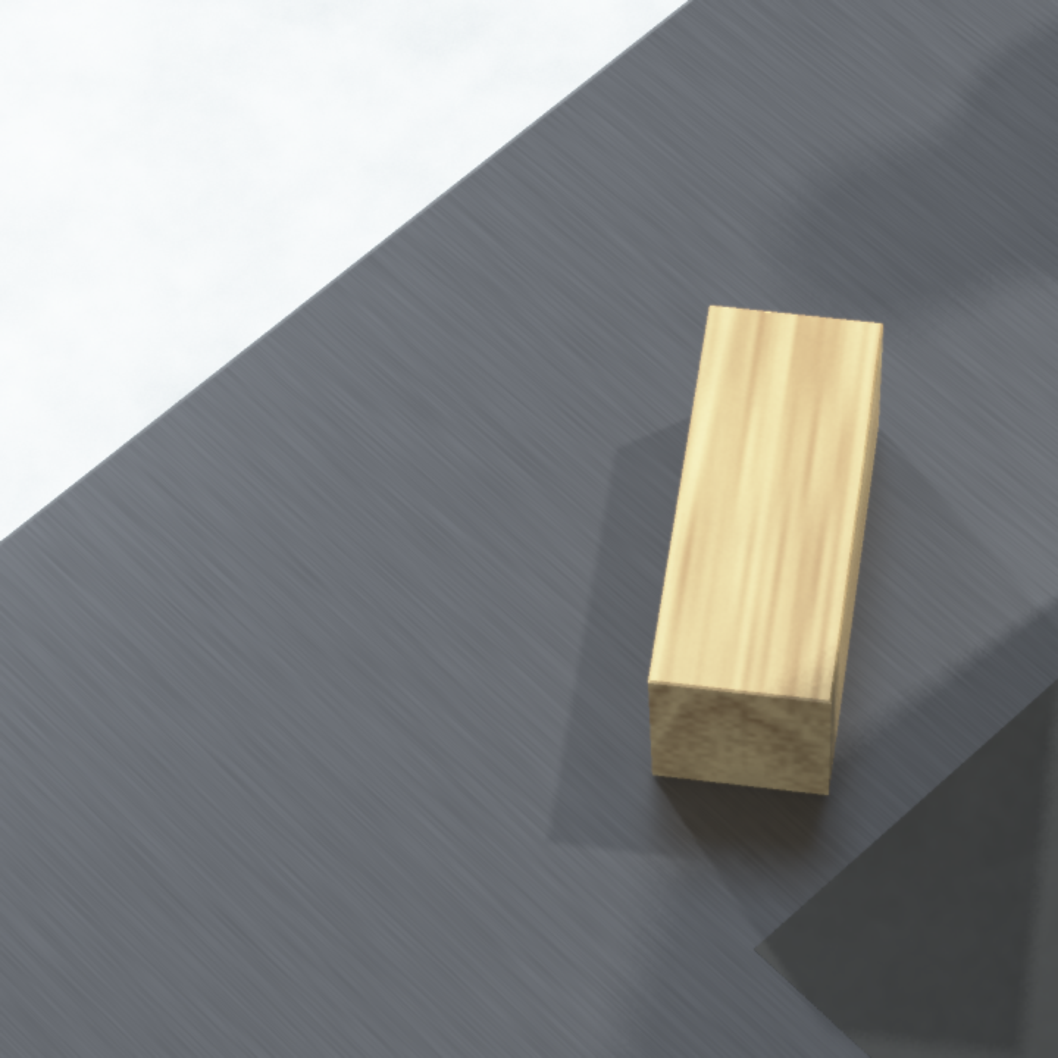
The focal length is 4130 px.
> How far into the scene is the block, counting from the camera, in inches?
30.6 in
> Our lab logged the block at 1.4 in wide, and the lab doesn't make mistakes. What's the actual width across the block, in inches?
1.4 in
